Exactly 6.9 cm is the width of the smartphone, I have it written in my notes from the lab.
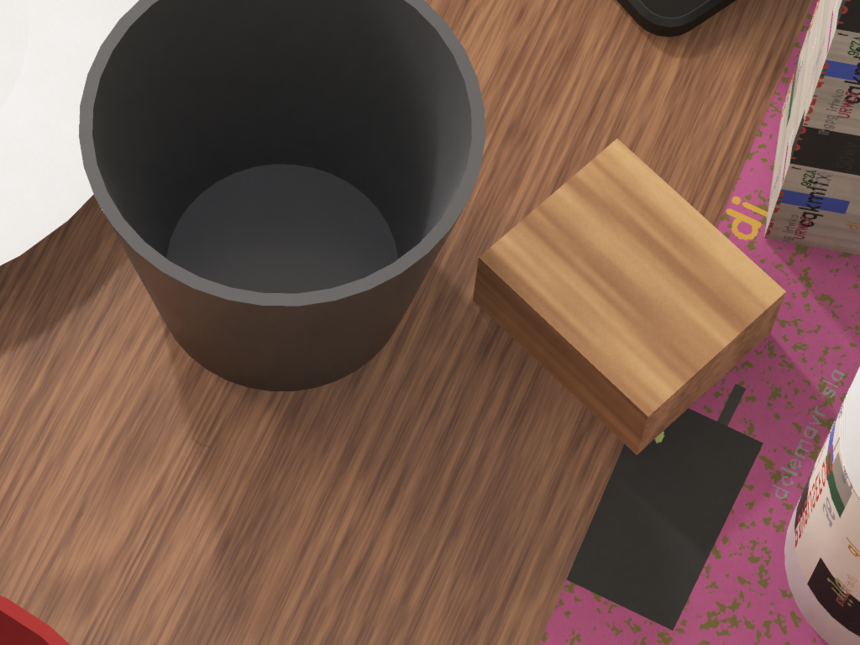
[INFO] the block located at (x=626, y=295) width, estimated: 6 cm
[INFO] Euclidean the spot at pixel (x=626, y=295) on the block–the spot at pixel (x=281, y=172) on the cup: 9.4 cm
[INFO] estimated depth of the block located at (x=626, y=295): 67.9 cm
